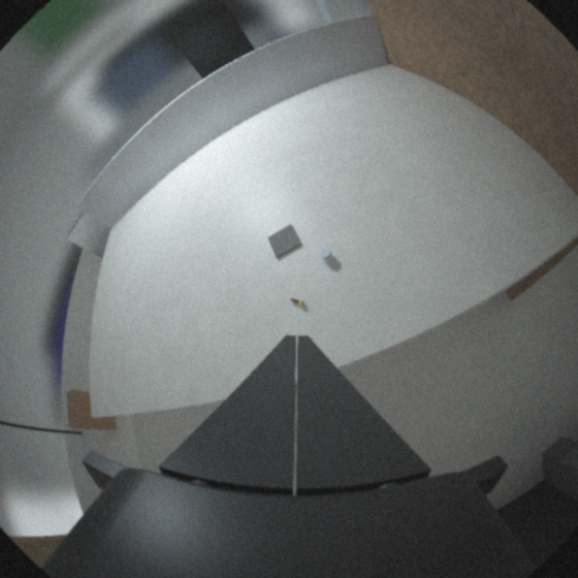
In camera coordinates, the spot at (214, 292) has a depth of 0.54 m.
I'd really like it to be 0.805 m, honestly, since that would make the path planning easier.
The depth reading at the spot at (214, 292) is 0.54 m.
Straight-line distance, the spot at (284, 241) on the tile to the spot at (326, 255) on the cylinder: 0.115 m.
